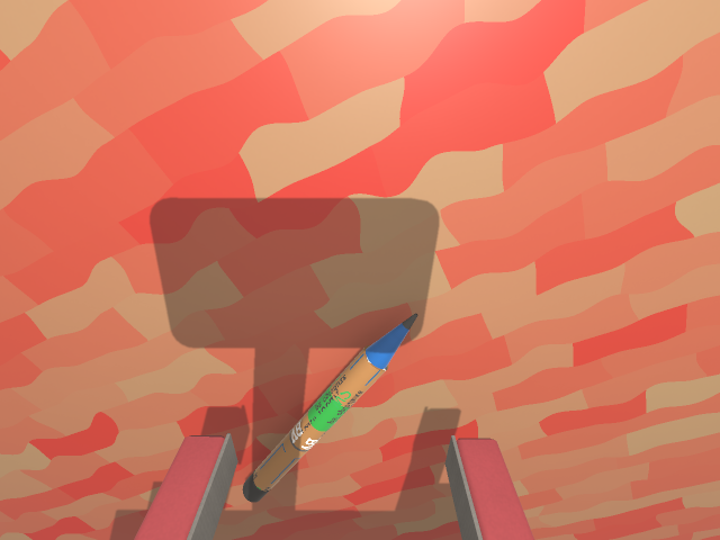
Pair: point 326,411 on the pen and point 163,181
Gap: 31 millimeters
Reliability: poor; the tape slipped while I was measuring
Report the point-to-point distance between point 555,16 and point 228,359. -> Roughly 137 millimeters.
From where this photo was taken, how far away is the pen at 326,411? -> Roughly 122 millimeters.
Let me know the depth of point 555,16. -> Roughly 75 millimeters.
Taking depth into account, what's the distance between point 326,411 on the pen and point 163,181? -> Roughly 91 millimeters.
